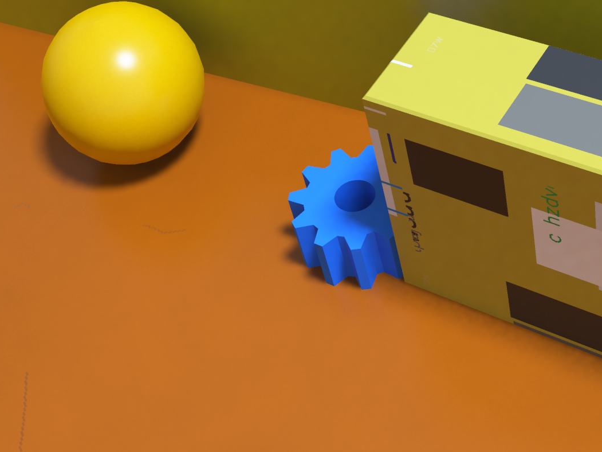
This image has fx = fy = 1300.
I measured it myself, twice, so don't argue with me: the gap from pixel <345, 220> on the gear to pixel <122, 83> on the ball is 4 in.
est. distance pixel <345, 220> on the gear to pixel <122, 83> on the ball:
4 in.
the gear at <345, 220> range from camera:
18 in.
